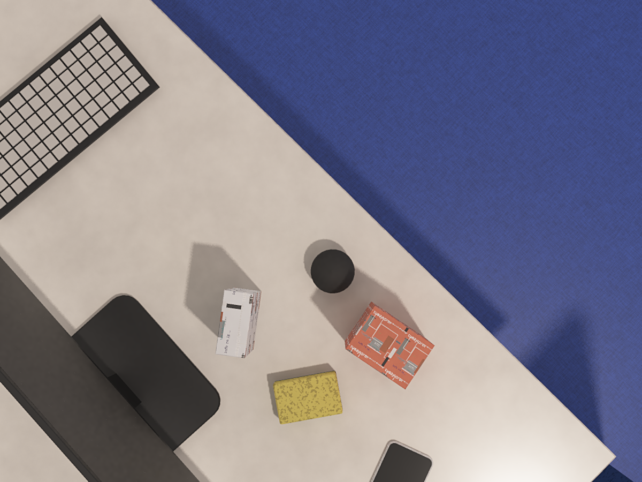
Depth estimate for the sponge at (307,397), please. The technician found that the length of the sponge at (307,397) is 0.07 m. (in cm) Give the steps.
True size = 7.0 cm (as stated)
Endpoints: (276, 403), (339, 391)
Apparent size = sqrt((339 - 276)^2 + (403 - 391)^2) = 64 px
Focal length: about 1190 px
Depth = focal length * true size / apparent size = 1190 * 7.0 / 64 = 130.2 cm
